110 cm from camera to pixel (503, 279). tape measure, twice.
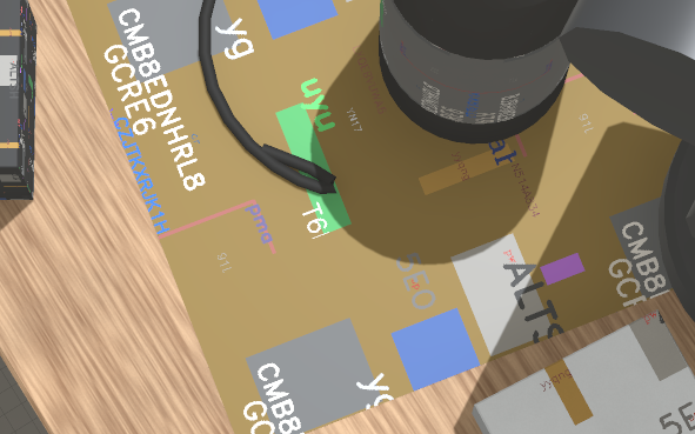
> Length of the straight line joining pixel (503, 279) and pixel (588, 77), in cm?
22.2 cm
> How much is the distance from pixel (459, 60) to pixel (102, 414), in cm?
18.8 cm
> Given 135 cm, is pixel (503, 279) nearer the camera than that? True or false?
true
